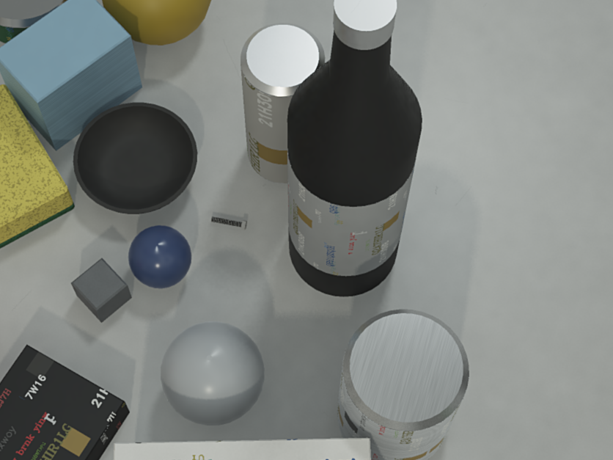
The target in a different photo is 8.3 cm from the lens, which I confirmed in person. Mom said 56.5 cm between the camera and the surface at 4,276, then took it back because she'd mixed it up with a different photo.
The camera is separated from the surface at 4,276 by 86.4 cm.
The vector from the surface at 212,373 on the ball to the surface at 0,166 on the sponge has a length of 22.2 cm.
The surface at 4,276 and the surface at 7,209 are 4.9 cm apart.
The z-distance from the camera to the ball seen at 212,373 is 77.1 cm.
